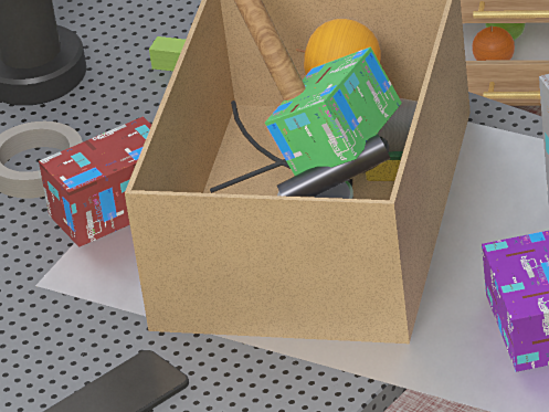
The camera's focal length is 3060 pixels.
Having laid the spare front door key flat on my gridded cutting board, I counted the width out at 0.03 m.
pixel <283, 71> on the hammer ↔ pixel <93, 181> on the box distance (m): 0.24
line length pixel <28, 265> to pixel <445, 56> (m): 0.47
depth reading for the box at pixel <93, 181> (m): 3.08
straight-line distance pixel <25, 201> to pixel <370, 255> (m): 0.47
